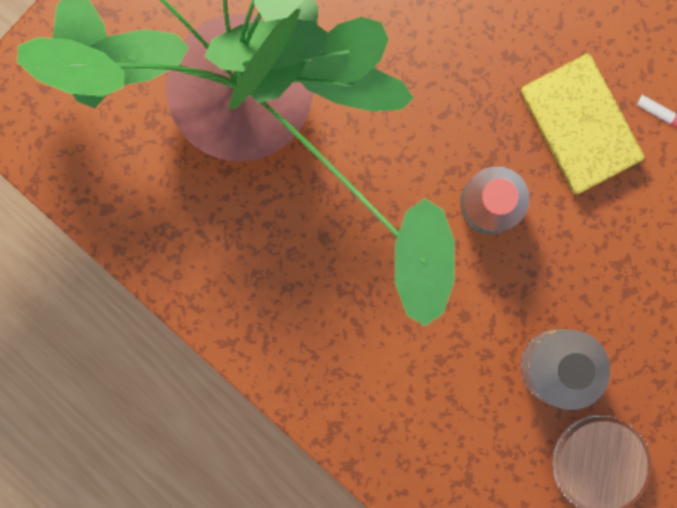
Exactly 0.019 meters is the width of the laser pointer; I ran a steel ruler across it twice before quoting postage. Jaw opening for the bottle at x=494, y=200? 0.06 meters
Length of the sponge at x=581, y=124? 0.1 meters
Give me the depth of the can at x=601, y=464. 2.2 meters
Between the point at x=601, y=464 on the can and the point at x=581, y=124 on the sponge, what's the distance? 0.3 meters
